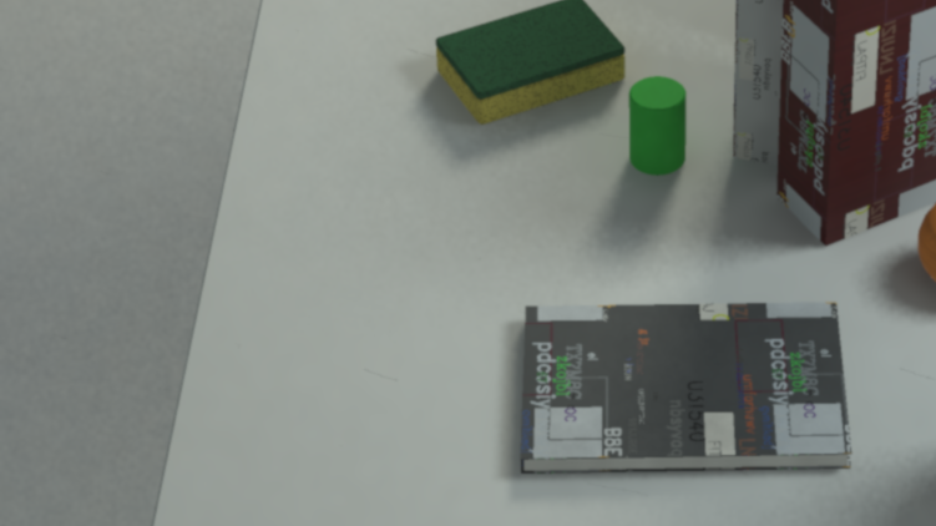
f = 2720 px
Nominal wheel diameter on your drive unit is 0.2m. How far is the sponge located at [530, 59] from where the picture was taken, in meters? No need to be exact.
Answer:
1.8
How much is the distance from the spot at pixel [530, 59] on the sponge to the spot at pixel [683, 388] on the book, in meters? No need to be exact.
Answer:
0.3
